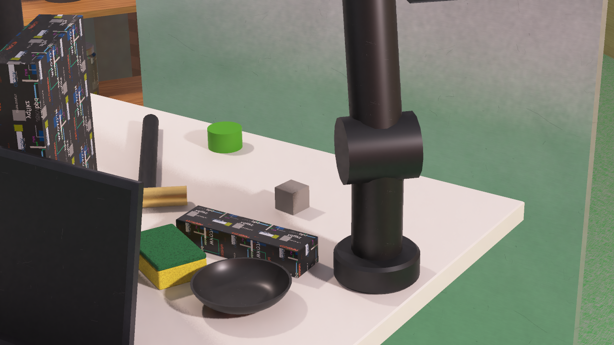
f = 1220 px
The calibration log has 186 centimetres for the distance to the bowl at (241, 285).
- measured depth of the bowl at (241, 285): 186 centimetres
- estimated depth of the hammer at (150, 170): 220 centimetres
